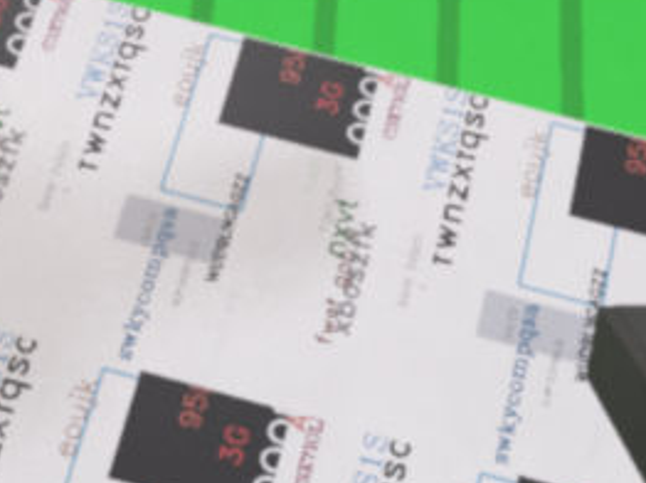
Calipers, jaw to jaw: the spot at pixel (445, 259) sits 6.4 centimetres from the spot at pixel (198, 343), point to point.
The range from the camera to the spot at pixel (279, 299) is 22.3 centimetres.
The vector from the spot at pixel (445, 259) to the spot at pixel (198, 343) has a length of 6.4 centimetres.
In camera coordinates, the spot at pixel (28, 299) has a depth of 21.7 centimetres.
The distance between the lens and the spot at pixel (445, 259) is 22.9 centimetres.
